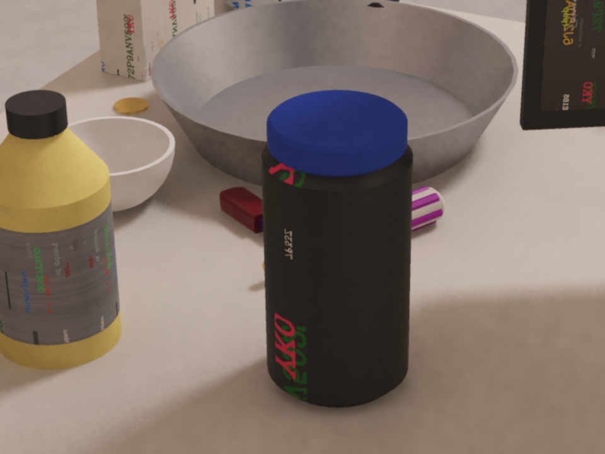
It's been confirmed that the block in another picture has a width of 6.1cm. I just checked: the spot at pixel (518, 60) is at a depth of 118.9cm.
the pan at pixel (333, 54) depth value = 117.5cm.
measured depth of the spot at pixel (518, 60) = 118.9cm.
